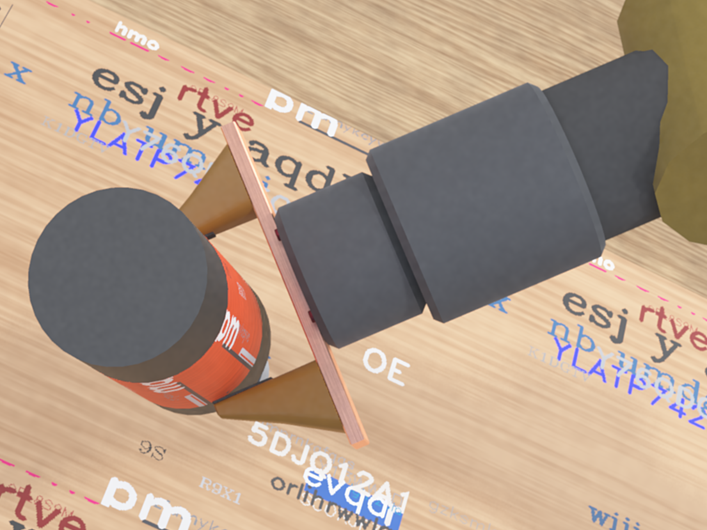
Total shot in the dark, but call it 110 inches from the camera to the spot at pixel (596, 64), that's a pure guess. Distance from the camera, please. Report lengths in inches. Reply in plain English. The range from the camera to the spot at pixel (596, 64) is 108.1 inches.
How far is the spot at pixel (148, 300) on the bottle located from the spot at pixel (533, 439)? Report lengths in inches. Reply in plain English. Between the spot at pixel (148, 300) on the bottle and the spot at pixel (533, 439), the distance is 21.1 inches.
